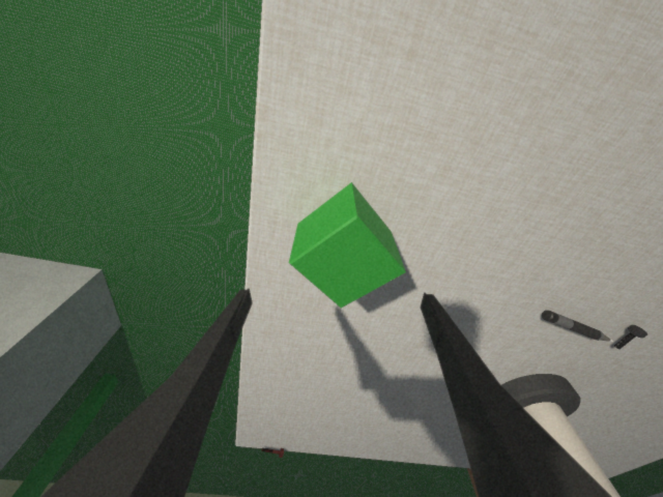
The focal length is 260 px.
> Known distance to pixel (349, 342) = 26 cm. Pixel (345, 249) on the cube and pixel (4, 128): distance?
133.9 cm
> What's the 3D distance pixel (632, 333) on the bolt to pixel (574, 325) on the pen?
6.1 cm
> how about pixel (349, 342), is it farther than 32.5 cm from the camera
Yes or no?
No
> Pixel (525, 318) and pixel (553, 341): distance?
5.4 cm
